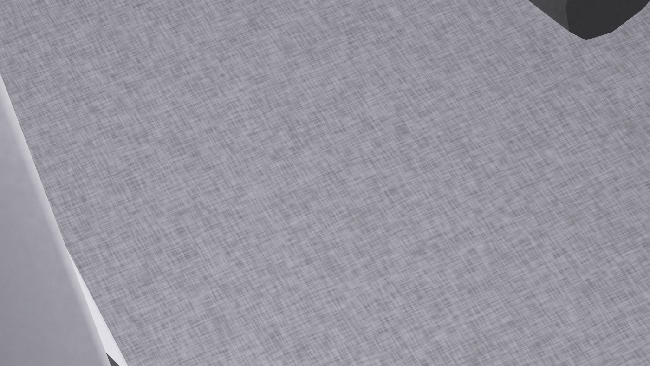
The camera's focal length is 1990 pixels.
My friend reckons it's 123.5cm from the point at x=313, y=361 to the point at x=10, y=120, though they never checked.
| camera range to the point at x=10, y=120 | 101.6cm |
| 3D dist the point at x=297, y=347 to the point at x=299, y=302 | 6.2cm |
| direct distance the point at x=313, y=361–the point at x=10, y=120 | 131.5cm |
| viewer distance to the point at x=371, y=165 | 247.1cm |
